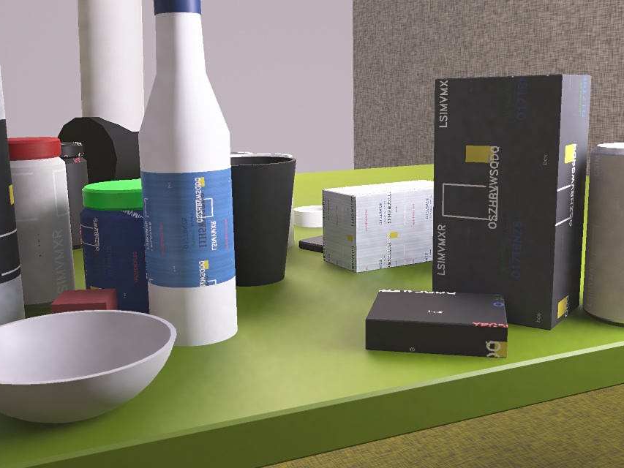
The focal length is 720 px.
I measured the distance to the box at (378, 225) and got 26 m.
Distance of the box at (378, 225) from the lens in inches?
It looks closer to 26 inches, so I'd double-check that 26 m.
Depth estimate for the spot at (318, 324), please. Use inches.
20.2 inches.
